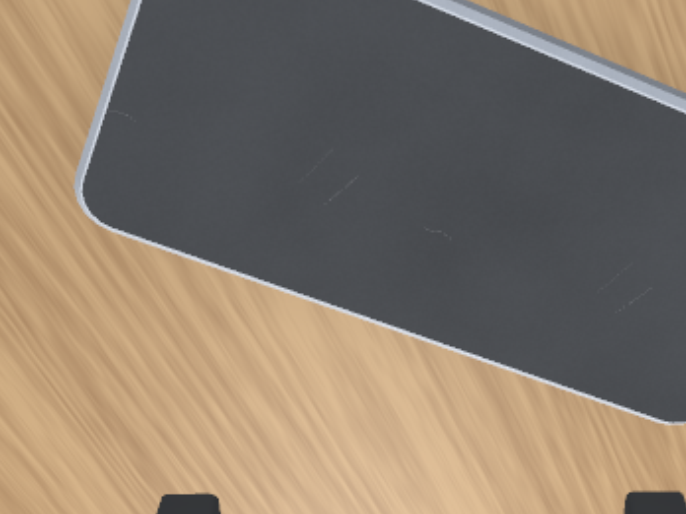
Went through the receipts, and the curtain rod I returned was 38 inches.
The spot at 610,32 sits 7 inches from the camera.
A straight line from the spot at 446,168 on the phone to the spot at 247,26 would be 2 inches long.
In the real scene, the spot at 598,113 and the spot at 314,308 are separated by 3 inches, point to point.
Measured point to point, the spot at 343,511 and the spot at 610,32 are 5 inches apart.
